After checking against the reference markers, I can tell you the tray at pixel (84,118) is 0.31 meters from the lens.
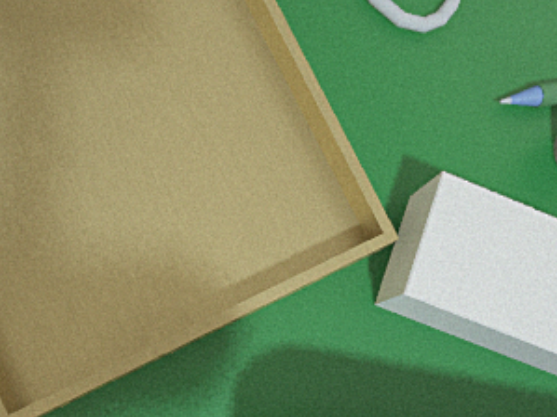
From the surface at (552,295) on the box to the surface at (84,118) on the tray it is 0.25 meters.
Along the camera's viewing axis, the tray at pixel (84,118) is 0.31 meters out.
